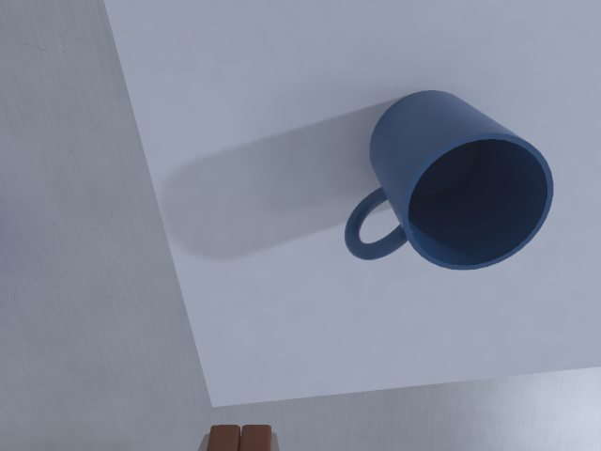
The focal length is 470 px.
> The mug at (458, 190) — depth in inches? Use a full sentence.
The z-distance from the camera to the mug at (458, 190) is 12.7 inches.
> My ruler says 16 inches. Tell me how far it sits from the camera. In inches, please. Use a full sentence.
The distance from the camera to the mug at (458, 190) is 16 inches.
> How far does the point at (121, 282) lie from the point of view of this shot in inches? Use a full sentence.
The point at (121, 282) sits 18.1 inches from the camera.
